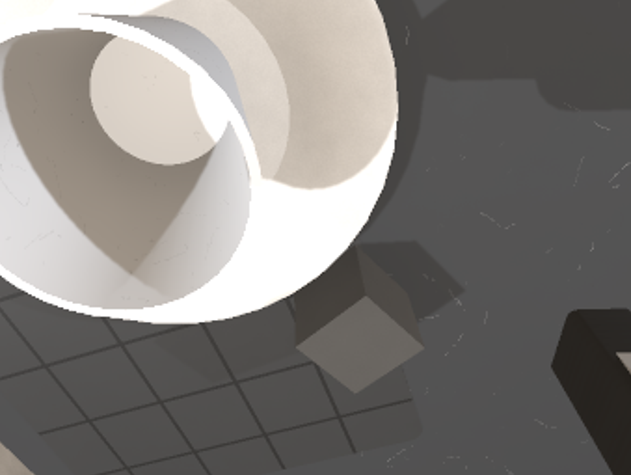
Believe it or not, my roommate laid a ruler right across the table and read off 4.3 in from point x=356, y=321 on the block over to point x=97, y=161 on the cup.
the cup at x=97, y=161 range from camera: 7.1 in
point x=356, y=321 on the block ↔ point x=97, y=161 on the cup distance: 4.3 in
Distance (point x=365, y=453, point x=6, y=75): 10.1 in
